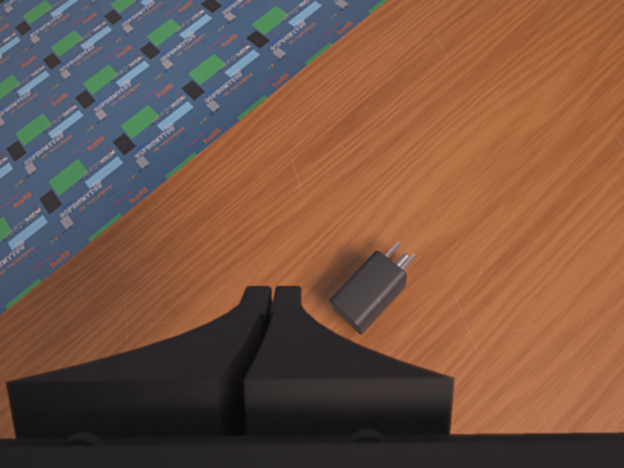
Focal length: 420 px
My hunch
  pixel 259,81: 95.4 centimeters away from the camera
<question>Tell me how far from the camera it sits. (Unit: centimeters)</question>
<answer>Around 122.7 centimeters.</answer>
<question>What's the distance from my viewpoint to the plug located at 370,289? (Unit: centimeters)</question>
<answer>Around 26 centimeters.</answer>
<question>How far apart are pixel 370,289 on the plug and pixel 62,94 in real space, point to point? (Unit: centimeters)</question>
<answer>Around 145.4 centimeters.</answer>
